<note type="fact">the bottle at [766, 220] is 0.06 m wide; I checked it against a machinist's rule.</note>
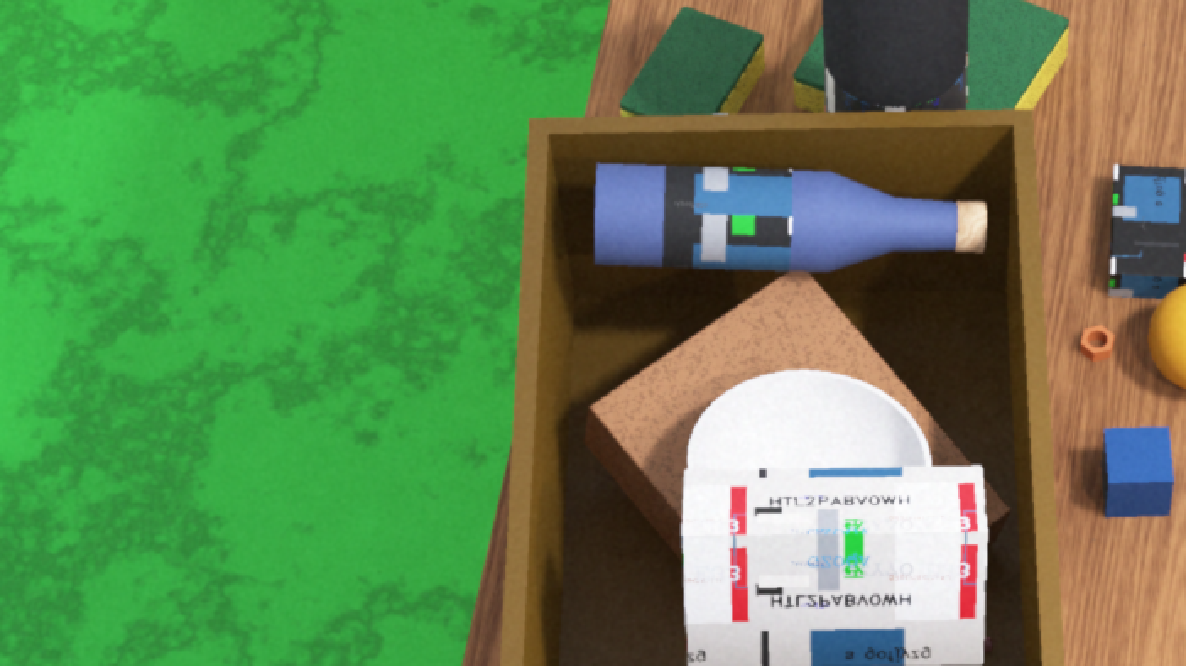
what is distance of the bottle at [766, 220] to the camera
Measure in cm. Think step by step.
Physical size = 6.0 cm (as stated)
Edges: (788, 269), (792, 171)
Apparent size = √((792 - 788)² + (269 - 171)²) = 98 px
Focal length ≈ 3120 px
Distance = focal length · physical size / apparent size = 3120 · 6.0 / 98 = 191.0 cm
